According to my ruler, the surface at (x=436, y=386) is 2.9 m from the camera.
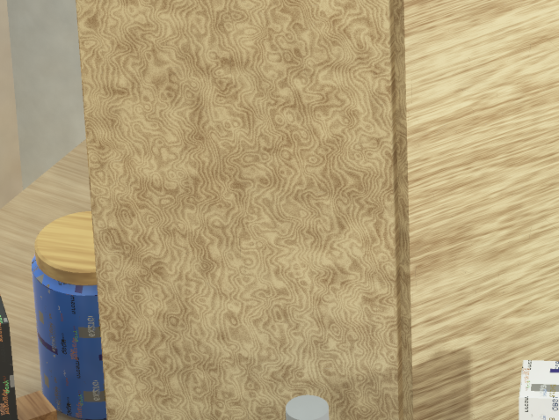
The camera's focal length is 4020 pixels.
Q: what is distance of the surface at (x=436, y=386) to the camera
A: Using the given value, 2.9 m.
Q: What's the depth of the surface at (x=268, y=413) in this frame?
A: 2.95 m.
